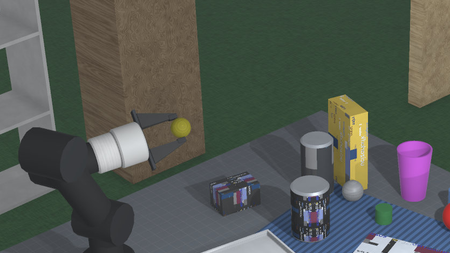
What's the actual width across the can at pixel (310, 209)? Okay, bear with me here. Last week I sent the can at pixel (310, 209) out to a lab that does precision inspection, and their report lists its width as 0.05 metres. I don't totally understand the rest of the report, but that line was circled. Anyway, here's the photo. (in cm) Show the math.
Real size: about 5.0 cm (from the question)
No estimate is needed, so the answer is 5.0 cm.
